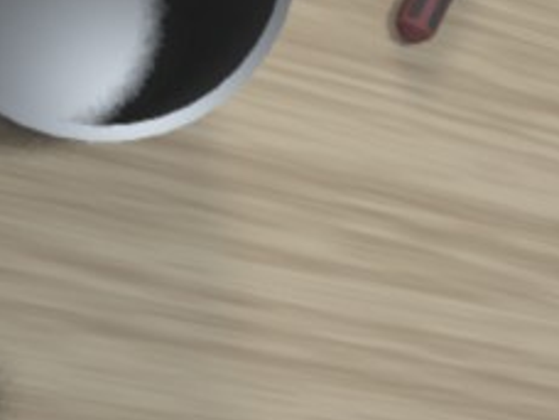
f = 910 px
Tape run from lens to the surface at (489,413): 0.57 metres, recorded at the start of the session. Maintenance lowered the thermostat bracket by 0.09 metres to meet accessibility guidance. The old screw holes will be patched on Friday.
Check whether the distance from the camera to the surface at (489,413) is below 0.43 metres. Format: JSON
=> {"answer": false}
